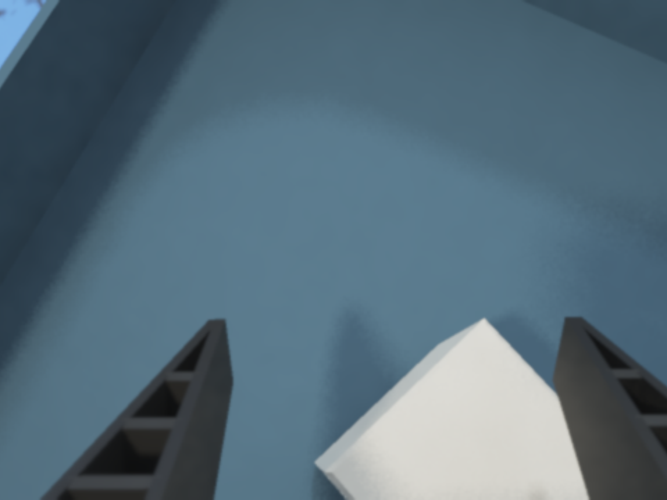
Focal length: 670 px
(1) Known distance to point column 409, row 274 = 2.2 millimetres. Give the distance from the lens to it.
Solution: That 2.2 millimetres doesn't fit this picture. I'd estimate 201 millimetres.
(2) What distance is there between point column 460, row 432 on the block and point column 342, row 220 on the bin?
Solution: 83 millimetres
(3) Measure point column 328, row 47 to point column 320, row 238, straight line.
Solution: 66 millimetres
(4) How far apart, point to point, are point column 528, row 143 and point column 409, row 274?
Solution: 60 millimetres
